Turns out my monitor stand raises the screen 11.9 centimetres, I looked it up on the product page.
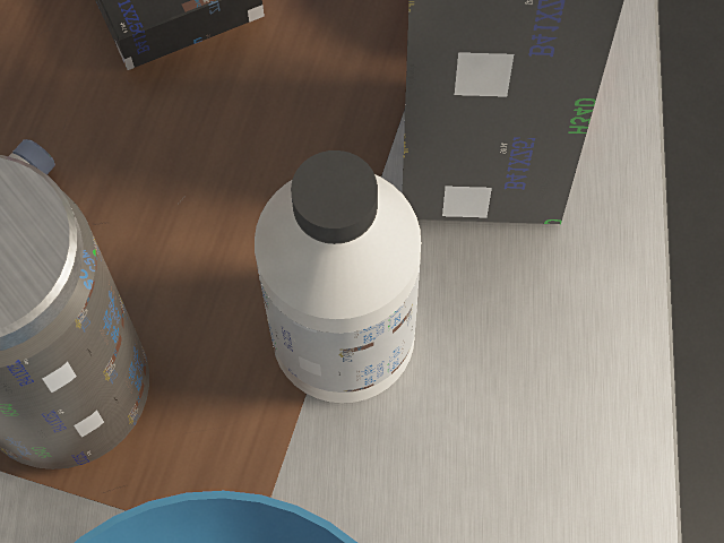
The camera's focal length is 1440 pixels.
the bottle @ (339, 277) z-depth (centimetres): 51.2
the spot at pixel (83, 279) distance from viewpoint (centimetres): 49.2
